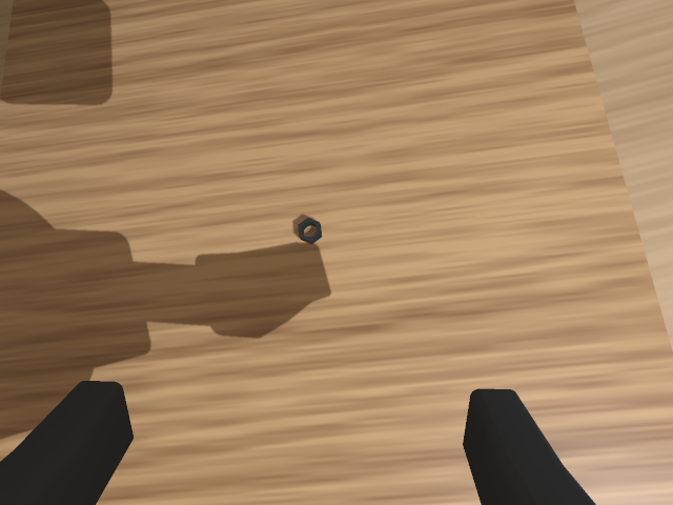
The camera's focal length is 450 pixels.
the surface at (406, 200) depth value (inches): 7.9
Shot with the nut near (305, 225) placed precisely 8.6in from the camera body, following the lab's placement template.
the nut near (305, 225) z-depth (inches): 8.6
